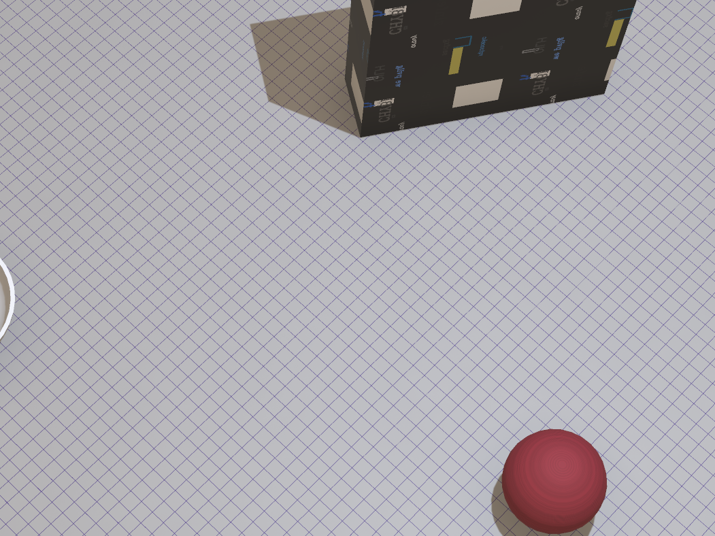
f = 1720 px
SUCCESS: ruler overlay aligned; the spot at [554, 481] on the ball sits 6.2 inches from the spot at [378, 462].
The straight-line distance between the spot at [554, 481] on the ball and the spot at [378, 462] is 6.2 inches.
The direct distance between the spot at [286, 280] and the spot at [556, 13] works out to 12.6 inches.
